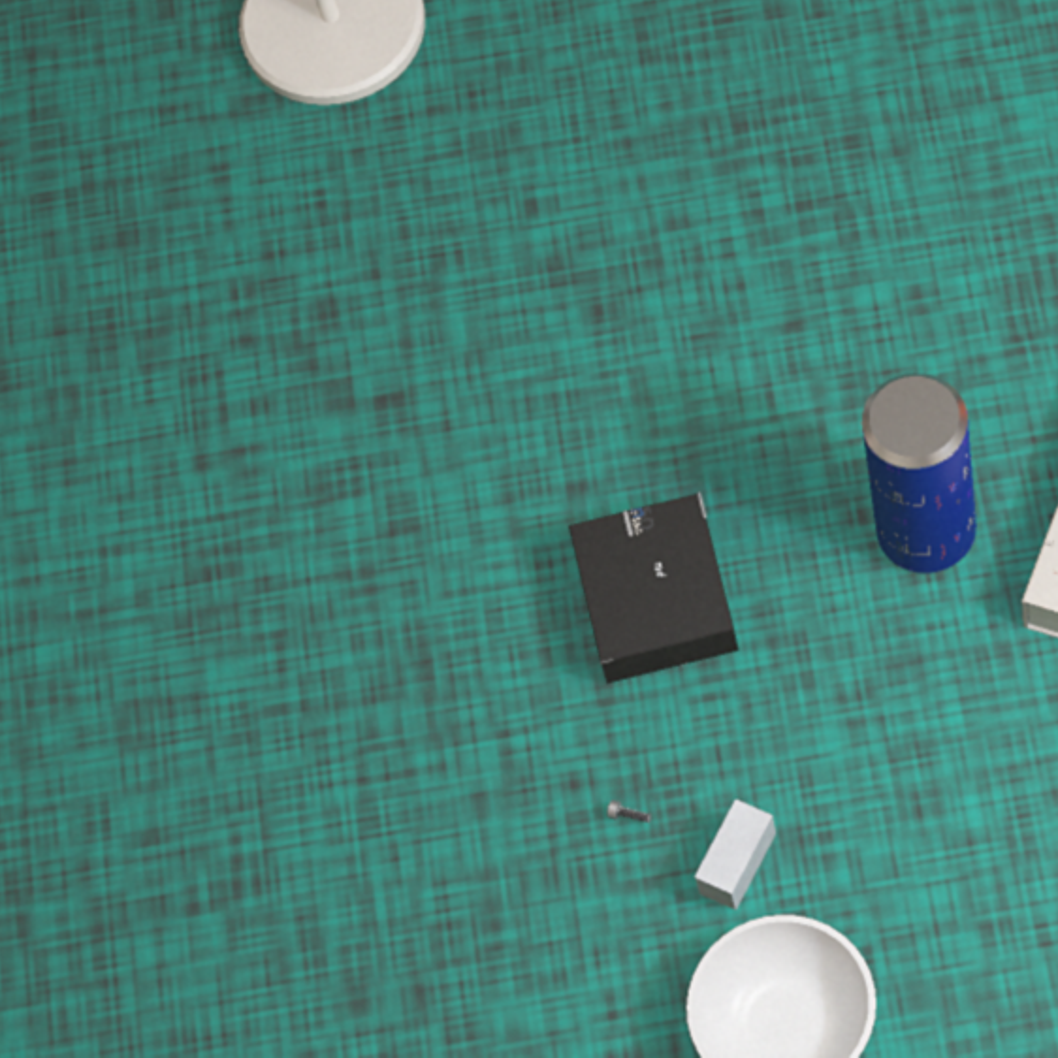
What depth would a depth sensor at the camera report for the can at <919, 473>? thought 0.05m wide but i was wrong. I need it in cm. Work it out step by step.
True size: about 5.0 cm
Edges: (870, 479), (969, 467)
Size in the image = sqrt((969 - 870)^2 + (479 - 467)^2) = 100 px
Focal length: about 3940 px
Distance = focal length * true size / size in the image = 3940 * 5.0 / 100 = 197.0 cm
